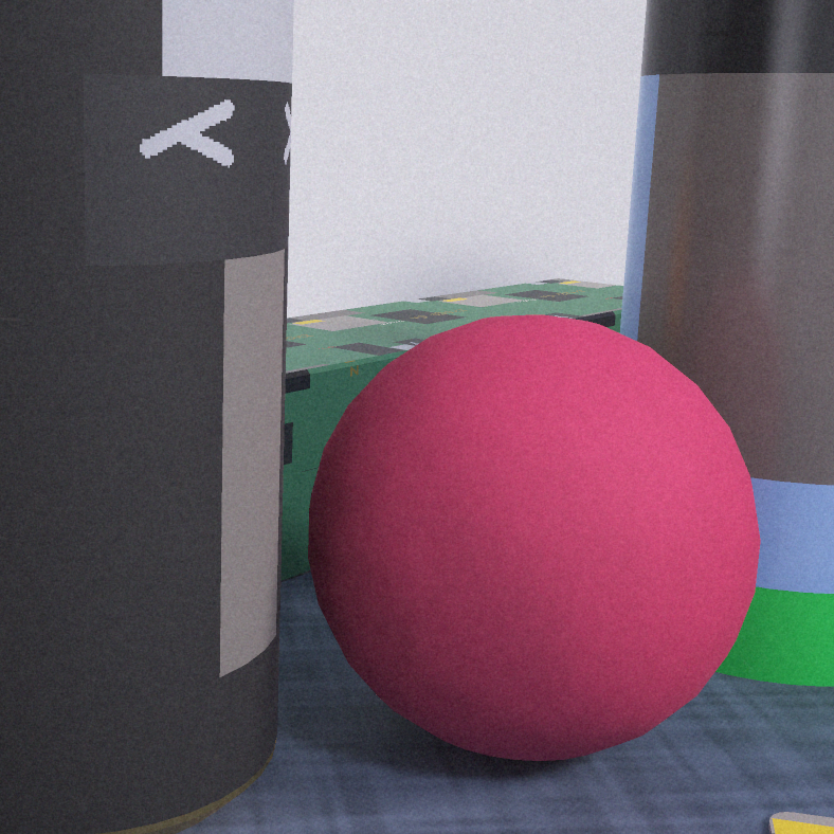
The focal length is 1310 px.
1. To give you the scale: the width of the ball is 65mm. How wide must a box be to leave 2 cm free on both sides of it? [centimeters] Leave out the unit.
10.5
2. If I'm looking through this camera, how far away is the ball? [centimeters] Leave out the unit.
17.3
